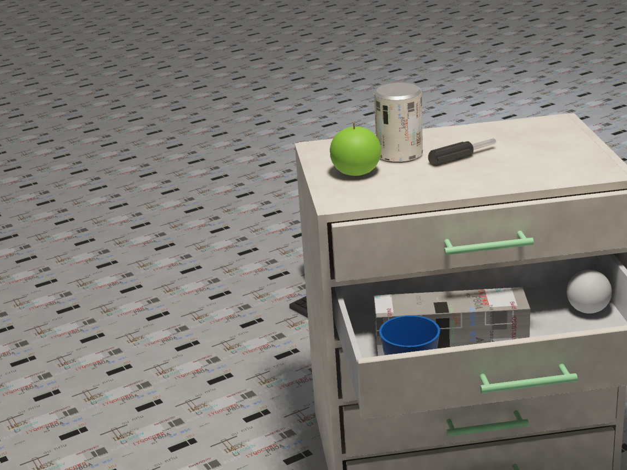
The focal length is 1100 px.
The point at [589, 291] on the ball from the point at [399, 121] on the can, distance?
38cm

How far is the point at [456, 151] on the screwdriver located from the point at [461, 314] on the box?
28cm

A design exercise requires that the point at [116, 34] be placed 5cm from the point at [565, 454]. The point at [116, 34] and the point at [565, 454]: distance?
324cm

